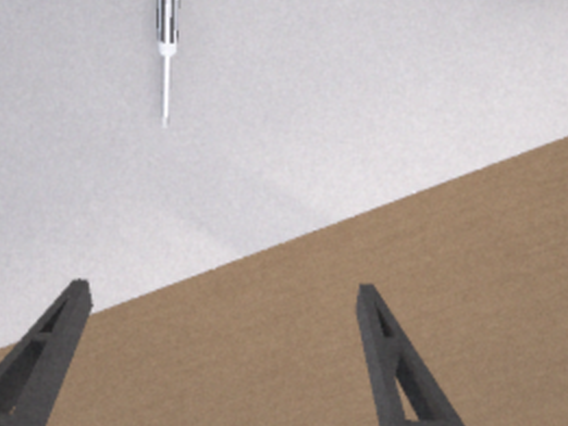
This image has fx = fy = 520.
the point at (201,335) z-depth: 1.8m
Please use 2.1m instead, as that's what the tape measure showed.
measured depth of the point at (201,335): 2.1m
